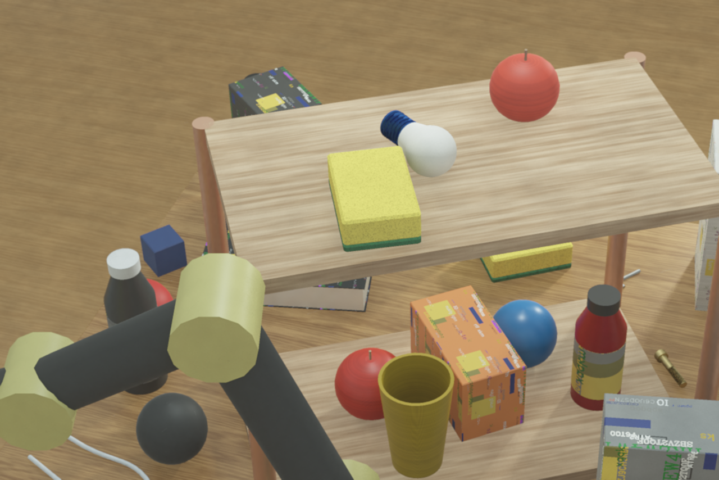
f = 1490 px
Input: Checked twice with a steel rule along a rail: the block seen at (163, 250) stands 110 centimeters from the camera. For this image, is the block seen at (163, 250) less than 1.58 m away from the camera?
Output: Yes.
